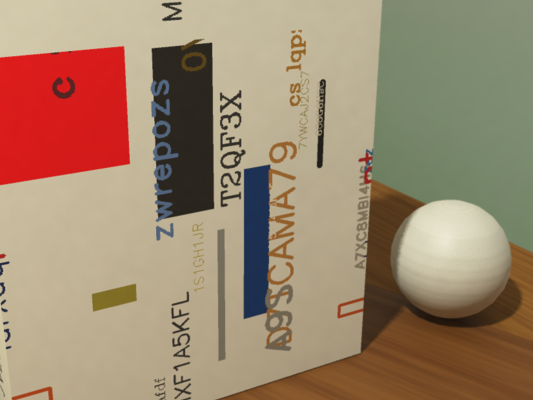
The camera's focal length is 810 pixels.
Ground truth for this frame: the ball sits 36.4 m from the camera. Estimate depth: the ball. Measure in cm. About 36.4 centimetres, going by the photo. Is 36.4 m a typo?
